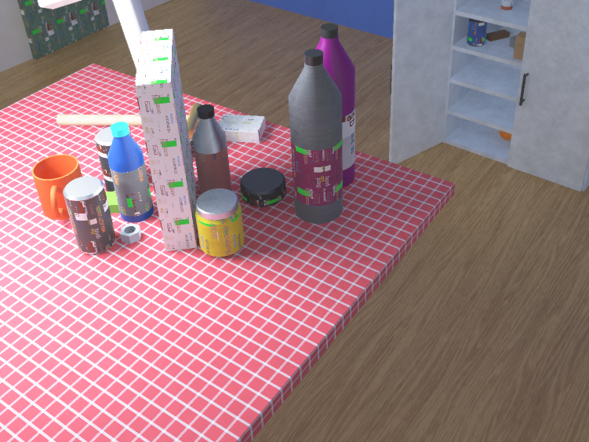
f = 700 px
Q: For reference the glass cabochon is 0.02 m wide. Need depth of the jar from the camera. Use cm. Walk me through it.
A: Real size ≈ 7.3 cm
Endpoints: (197, 225), (241, 220)
Size in the image = √((241 - 197)² + (225 - 220)²) = 44 px
Depth = focal length · real size / size in the image = 700 · 7.3 / 44 = 116.1 cm
